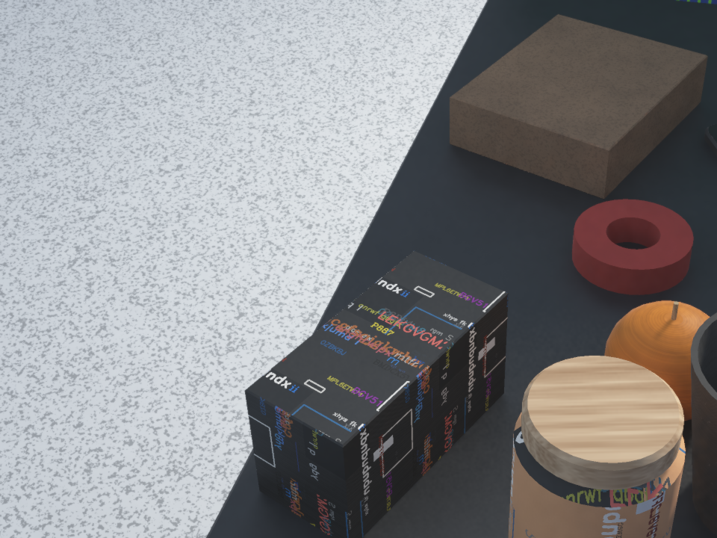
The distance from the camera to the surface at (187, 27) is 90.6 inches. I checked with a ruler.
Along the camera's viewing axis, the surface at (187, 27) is 90.6 inches out.
